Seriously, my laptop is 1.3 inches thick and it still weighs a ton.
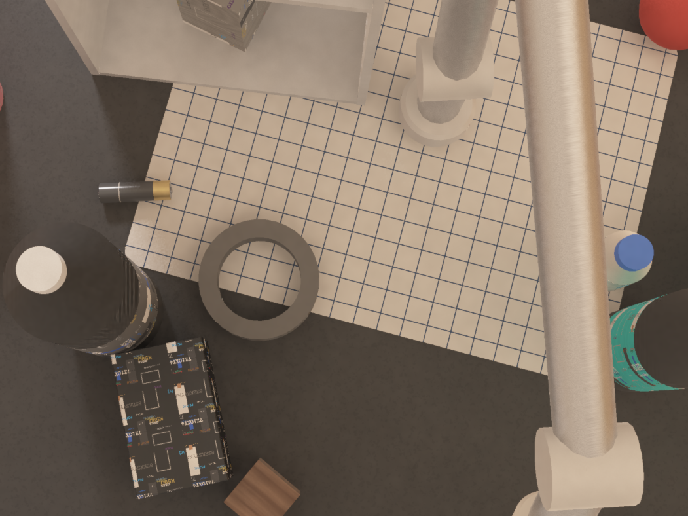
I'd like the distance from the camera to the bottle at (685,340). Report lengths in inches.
33.6 inches
